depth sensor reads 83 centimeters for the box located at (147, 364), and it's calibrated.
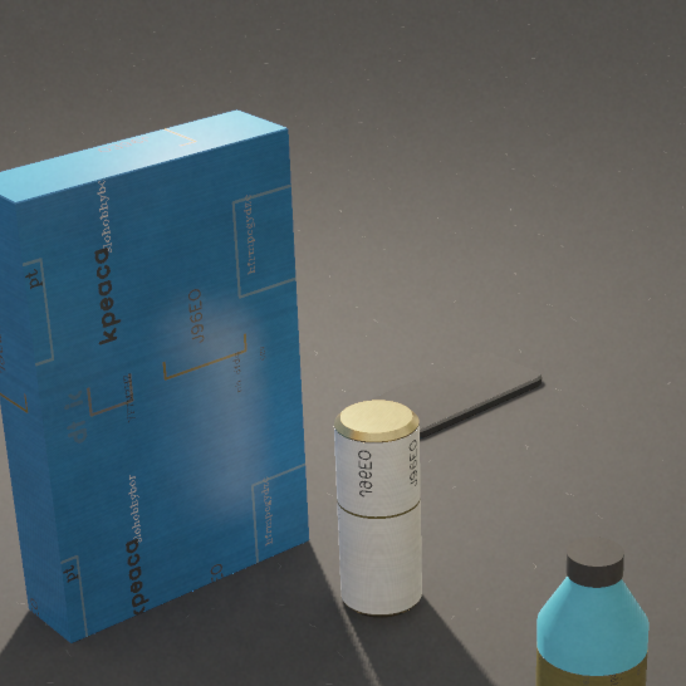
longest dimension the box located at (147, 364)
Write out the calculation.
Distance ≈ 83.0 cm (given)
Endpoints: (126, 139), (189, 592)
Apparent size = sqrt((189 - 126)^2 + (592 - 139)^2) = 457 px
Focal length ≈ 1790 px
Real size = distance * apparent size / focal length = 83.0 * 457 / 1790 = 21.2 cm
